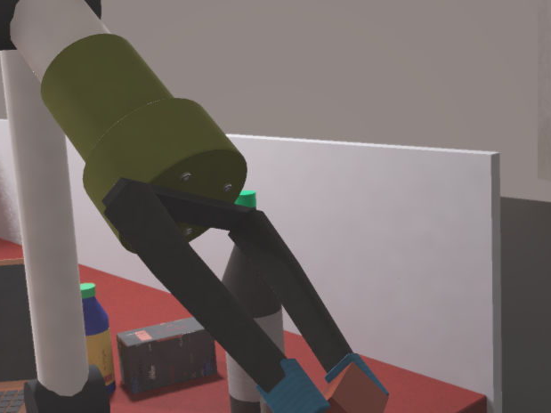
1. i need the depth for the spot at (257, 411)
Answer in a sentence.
The distance from the camera to the spot at (257, 411) is 101.6 cm.
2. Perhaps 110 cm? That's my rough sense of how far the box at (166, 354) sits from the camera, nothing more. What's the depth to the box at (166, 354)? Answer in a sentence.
The camera is separated from the box at (166, 354) by 116.6 cm.
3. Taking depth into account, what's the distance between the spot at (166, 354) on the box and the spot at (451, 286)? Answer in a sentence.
The direct distance between the spot at (166, 354) on the box and the spot at (451, 286) works out to 41.8 cm.
